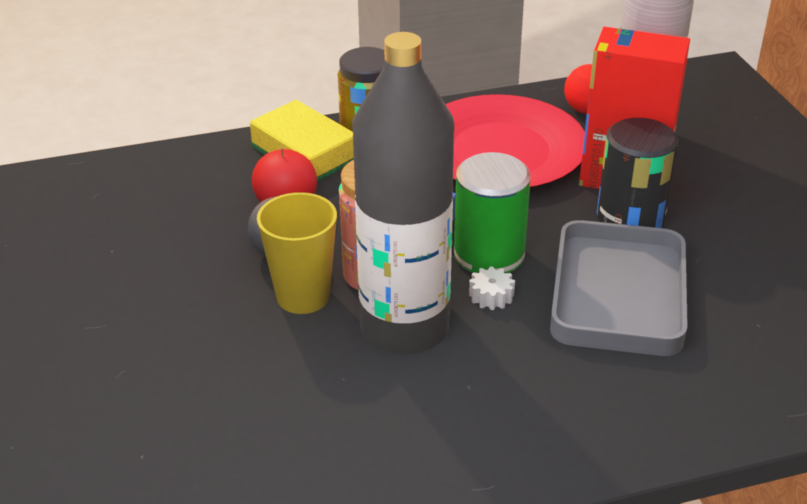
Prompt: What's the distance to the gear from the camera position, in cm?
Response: About 114.7 cm.

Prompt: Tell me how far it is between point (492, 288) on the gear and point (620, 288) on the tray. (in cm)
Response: The distance is about 13.4 cm.

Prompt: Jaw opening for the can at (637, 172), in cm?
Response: Approximately 7.2 cm.

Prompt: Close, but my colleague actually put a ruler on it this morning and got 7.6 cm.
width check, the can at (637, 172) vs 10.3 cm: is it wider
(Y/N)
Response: N

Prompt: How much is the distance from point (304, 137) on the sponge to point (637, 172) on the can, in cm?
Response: It comes to 40.6 cm.

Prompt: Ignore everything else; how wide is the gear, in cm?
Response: 4.6 cm wide.

